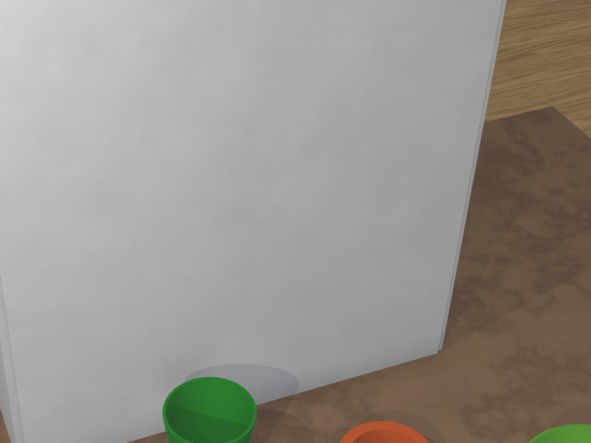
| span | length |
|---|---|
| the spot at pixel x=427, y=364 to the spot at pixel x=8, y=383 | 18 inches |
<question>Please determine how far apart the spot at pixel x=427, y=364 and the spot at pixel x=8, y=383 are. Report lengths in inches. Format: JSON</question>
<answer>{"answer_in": 18}</answer>
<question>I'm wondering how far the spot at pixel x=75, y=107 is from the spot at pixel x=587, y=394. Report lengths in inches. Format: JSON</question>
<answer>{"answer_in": 25.5}</answer>
